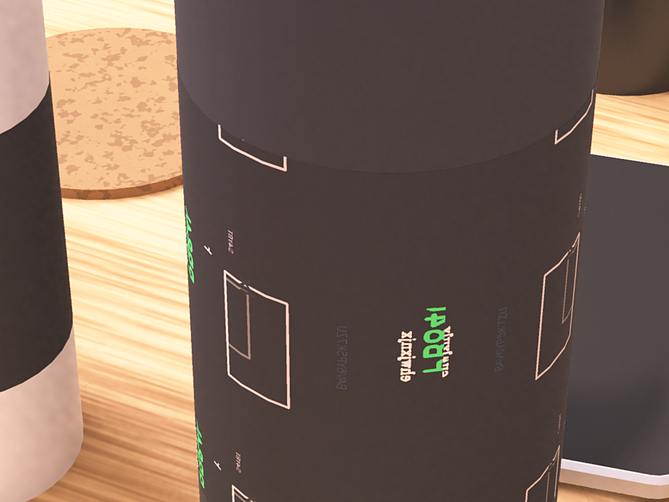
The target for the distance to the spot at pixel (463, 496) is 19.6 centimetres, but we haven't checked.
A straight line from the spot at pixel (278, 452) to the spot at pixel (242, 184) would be 6.9 centimetres long.
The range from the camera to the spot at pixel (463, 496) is 45.3 centimetres.
